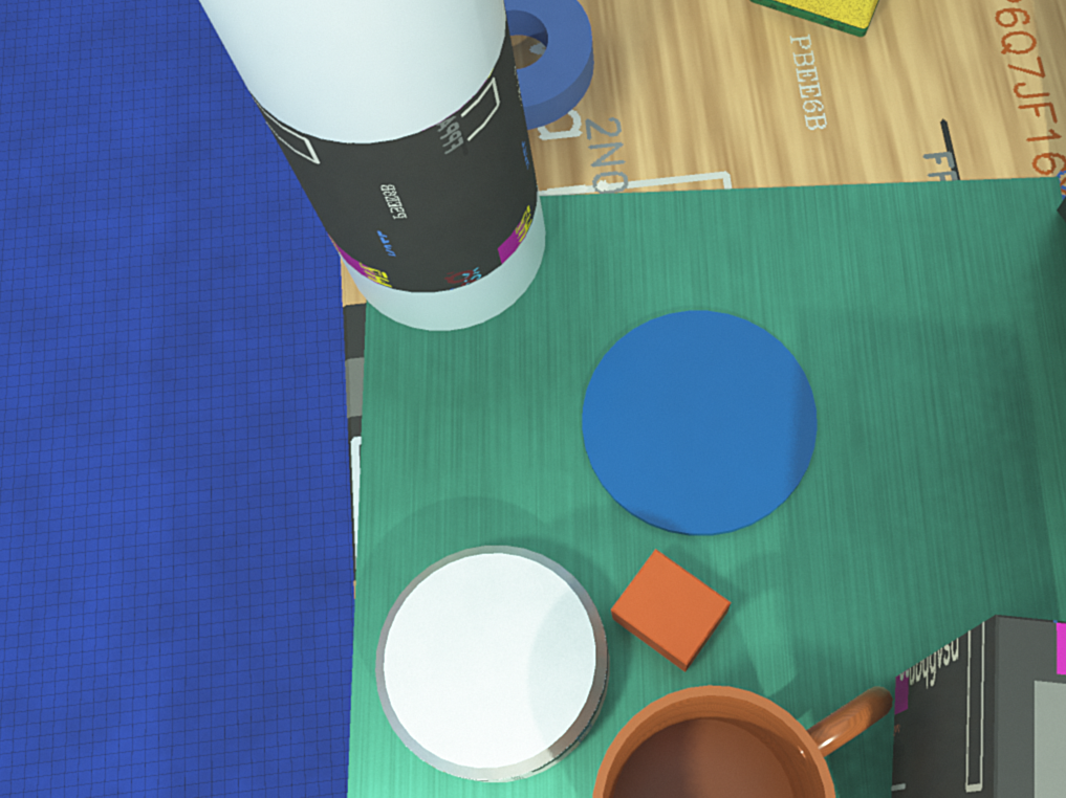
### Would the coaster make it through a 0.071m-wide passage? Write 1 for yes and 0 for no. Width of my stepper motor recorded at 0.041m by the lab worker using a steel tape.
0

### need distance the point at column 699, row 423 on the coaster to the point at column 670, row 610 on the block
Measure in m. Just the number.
0.084

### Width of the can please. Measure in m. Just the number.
0.085

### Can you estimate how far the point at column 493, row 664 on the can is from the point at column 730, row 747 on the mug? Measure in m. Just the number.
0.097

